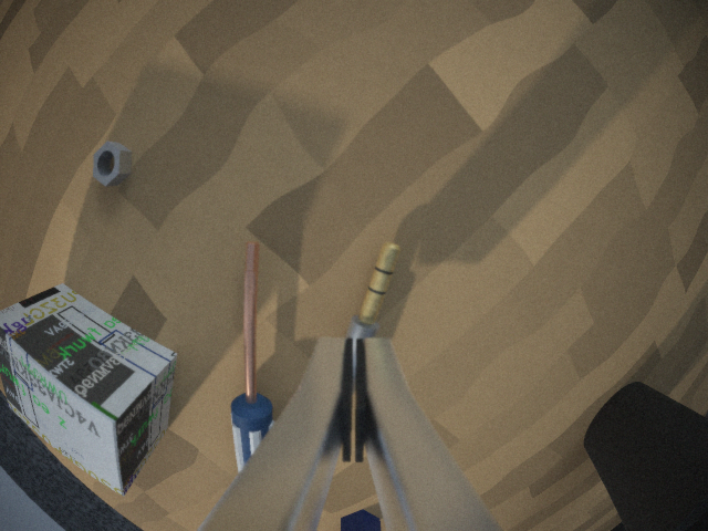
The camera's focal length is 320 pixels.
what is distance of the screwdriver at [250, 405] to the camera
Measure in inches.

About 4.5 inches.

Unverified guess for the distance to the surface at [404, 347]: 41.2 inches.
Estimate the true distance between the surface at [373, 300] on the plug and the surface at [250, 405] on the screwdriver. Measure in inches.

About 2.6 inches.

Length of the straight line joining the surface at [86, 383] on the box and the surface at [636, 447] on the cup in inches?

About 9.7 inches.

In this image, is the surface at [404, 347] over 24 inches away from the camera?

Nope.

